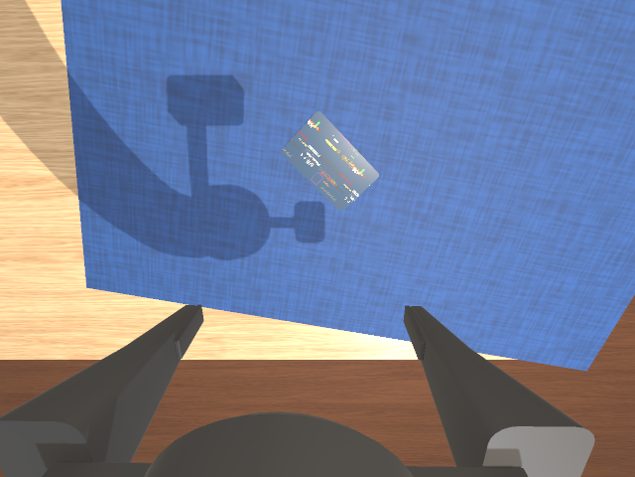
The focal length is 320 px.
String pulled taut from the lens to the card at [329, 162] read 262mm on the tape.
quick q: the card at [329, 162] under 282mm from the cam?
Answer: yep
